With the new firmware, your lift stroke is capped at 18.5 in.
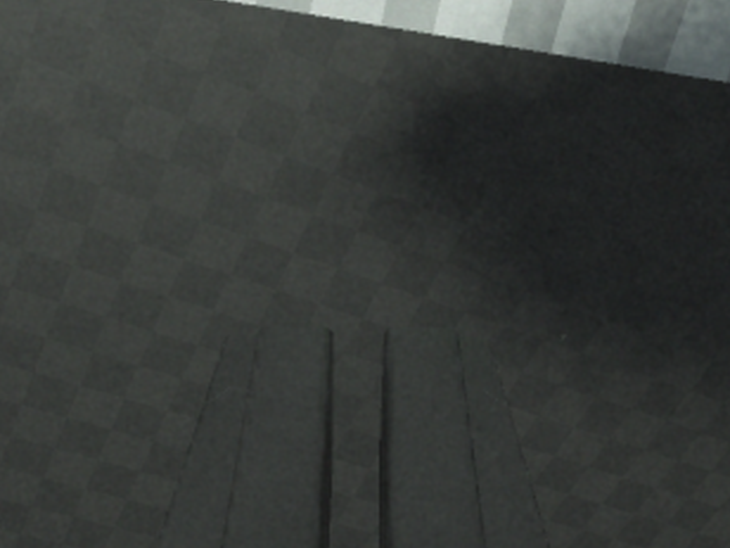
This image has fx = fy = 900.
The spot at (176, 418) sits 8.6 in from the camera.
